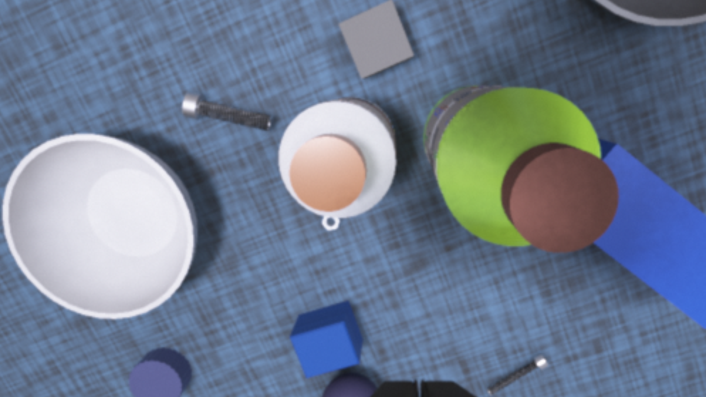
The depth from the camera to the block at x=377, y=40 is 0.261 metres.
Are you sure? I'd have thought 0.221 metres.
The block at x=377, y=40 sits 0.261 metres from the camera.
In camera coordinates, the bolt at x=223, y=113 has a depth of 0.294 metres.
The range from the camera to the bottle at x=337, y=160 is 0.194 metres.
